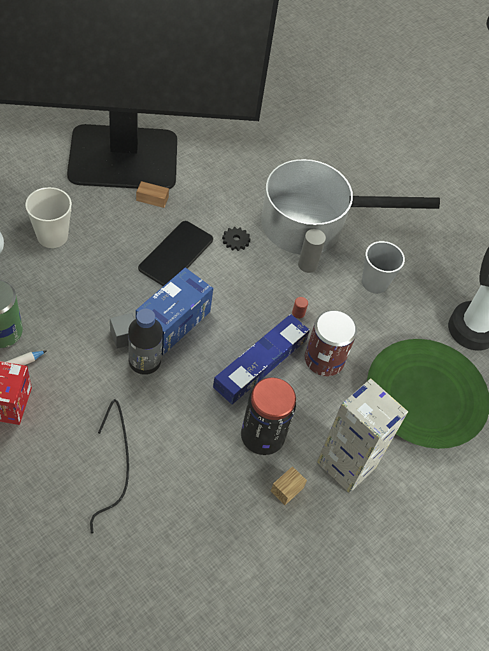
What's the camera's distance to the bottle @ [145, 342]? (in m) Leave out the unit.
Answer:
1.39
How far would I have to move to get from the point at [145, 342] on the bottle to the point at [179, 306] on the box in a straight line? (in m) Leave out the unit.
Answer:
0.11
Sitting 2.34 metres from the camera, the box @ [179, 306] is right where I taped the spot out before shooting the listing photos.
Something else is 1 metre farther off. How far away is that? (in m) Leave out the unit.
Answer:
3.34
